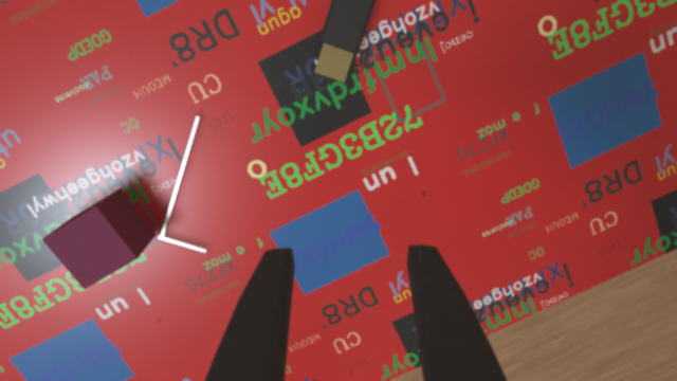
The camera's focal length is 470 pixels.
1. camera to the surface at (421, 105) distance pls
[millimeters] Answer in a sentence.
The surface at (421, 105) sits about 299 mm away.
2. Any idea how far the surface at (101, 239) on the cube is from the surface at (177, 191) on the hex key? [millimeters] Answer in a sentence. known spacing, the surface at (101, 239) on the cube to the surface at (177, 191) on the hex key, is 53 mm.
No need to estimate: it's 53 mm.
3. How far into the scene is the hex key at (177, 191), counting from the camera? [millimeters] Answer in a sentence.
It's 298 mm away.
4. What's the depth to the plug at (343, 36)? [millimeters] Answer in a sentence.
The depth is 271 mm.
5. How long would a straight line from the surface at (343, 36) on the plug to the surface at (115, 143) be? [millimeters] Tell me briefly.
Straight line: 155 mm.
